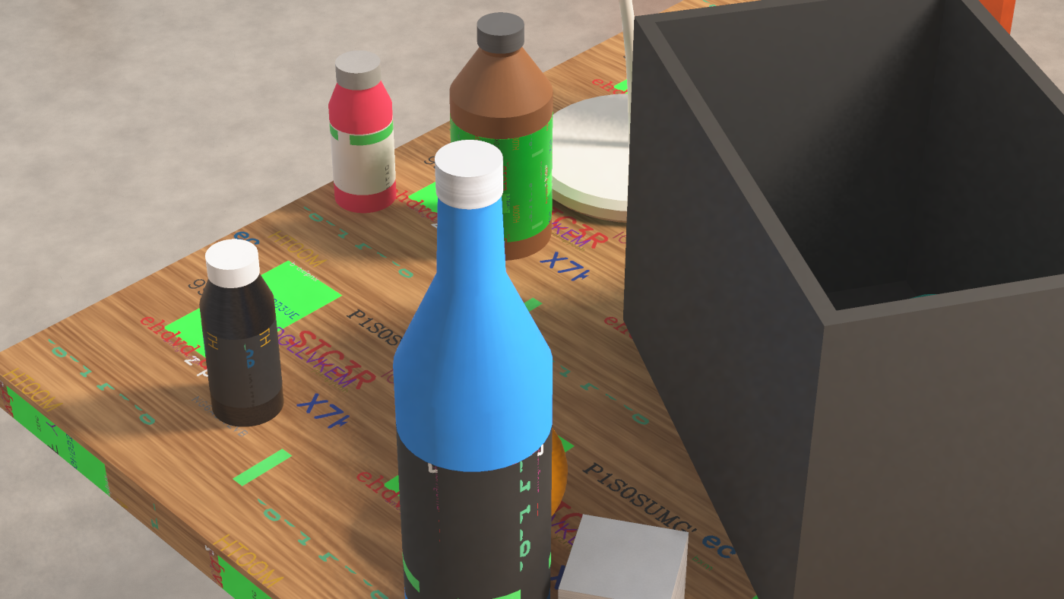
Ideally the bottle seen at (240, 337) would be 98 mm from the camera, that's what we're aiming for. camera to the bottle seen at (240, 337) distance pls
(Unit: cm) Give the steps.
True size ≈ 4.3 cm
Opposite edges: (203, 337), (276, 328)
Apparent size = √((276 − 203)² + (337 − 328)²) = 74 px
Focal length ≈ 2000 px
Depth = focal length × true size / apparent size = 2000 × 4.3 / 74 = 116.2 cm
